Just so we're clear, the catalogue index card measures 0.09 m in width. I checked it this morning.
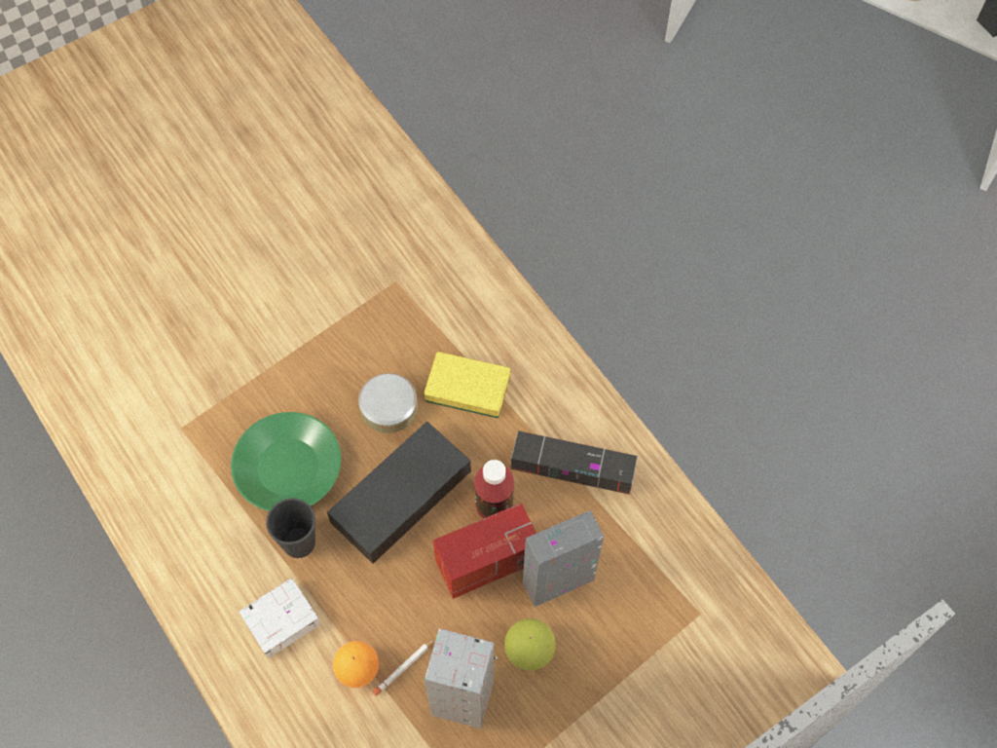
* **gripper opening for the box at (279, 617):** 0.08 m
